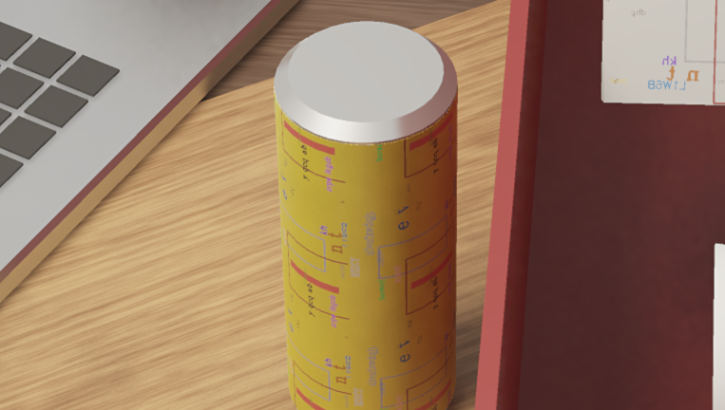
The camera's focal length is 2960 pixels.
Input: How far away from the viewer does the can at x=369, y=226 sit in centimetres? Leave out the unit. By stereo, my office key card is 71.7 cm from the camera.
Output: 85.7
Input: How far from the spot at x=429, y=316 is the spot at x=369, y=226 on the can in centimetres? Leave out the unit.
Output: 4.8
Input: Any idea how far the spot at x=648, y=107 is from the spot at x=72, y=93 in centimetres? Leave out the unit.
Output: 20.1
